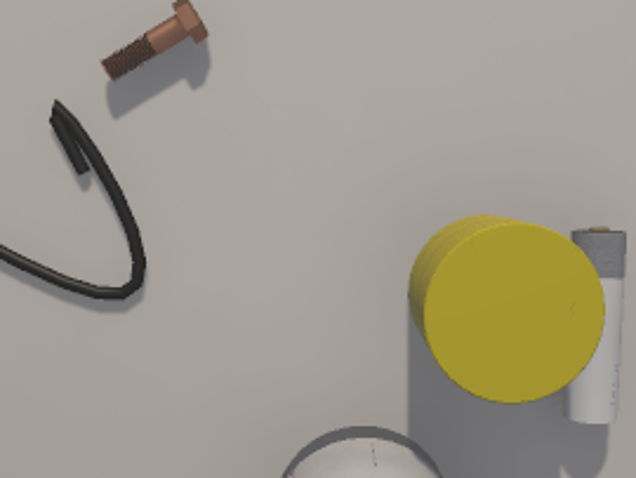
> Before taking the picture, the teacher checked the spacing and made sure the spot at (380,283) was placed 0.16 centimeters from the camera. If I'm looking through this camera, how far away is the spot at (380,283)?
That 0.16 centimeters doesn't fit this picture. I'd estimate 30.3 centimeters.
